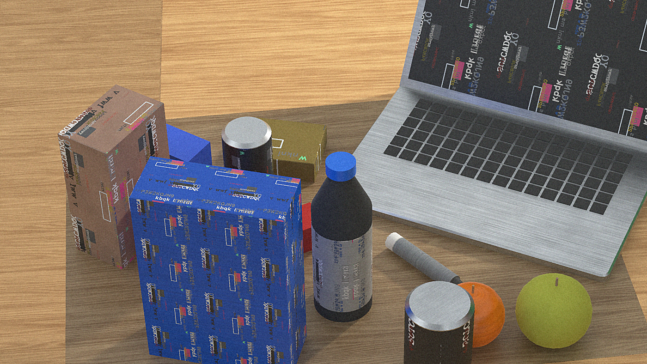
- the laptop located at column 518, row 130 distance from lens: 1.9 m
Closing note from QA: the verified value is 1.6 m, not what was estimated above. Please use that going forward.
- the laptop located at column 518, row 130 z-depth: 1.6 m
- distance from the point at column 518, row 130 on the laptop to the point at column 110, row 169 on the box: 0.4 m
